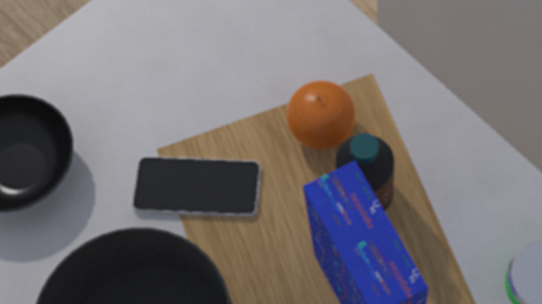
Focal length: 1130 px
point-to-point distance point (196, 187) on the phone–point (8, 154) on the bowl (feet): 0.8
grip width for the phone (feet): 0.2
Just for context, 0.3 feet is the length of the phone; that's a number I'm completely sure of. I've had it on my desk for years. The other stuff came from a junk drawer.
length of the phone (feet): 0.3
